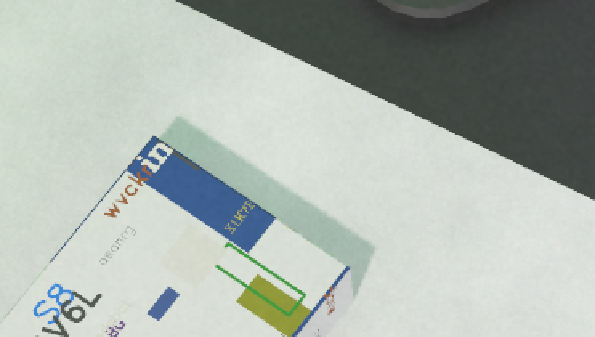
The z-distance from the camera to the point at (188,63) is 114.2 cm.
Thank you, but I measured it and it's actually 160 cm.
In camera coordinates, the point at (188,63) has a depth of 160 cm.
